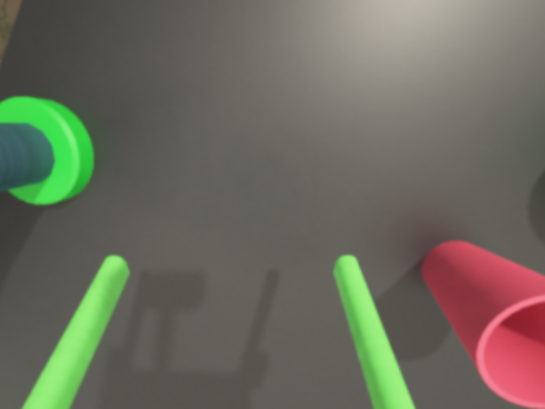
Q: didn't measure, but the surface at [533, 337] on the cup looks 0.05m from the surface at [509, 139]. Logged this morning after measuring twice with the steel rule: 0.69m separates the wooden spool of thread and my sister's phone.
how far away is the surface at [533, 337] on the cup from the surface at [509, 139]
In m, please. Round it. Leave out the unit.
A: 0.13
